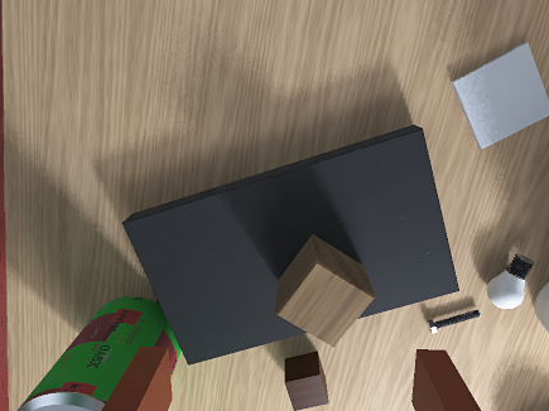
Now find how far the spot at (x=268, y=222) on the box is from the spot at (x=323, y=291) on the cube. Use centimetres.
6.3
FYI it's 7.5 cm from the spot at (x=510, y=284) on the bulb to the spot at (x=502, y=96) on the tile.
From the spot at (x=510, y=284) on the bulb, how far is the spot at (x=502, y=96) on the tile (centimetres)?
7.5
